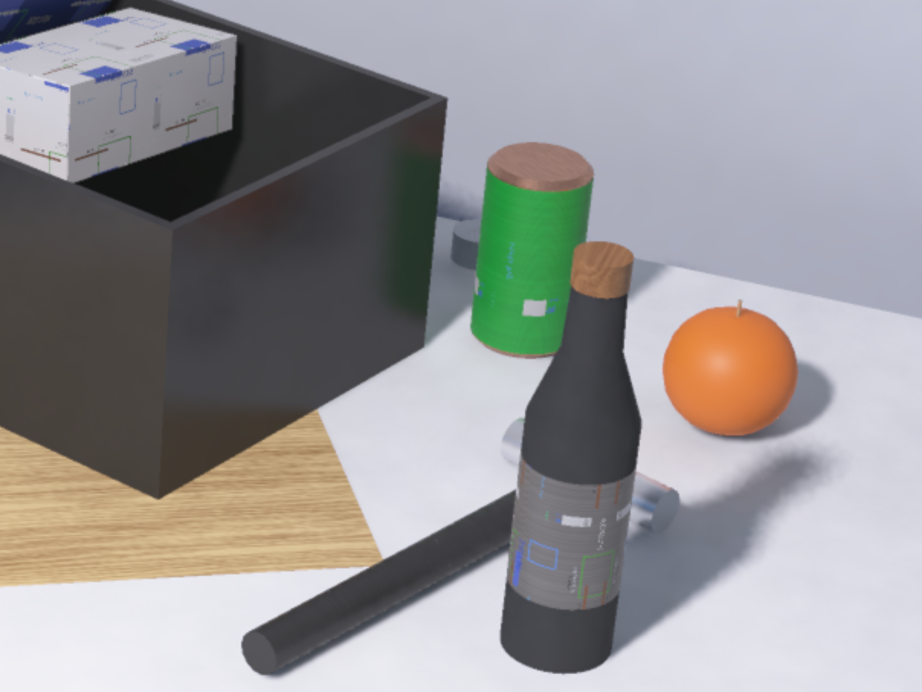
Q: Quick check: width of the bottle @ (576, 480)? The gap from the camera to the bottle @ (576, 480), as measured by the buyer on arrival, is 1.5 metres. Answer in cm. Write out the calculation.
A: Depth ≈ 150.0 cm (given)
Opposite edges: (520, 449), (635, 464)
Size in pixels = √((635 − 520)² + (464 − 449)²) = 116 px
Focal length ≈ 3130 px
Real size = depth × size in pixels / focal length = 150.0 × 116 / 3130 = 5.6 cm
